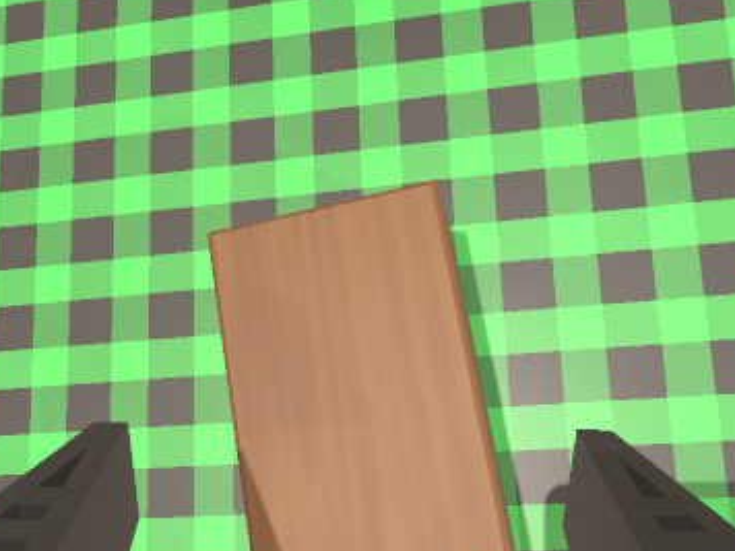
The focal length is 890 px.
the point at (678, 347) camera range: 17 centimetres
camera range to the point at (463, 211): 19 centimetres
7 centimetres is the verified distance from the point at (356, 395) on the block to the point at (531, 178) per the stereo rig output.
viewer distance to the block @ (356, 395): 16 centimetres
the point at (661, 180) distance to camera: 19 centimetres
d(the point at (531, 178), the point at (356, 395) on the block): 7 centimetres
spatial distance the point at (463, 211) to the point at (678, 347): 5 centimetres
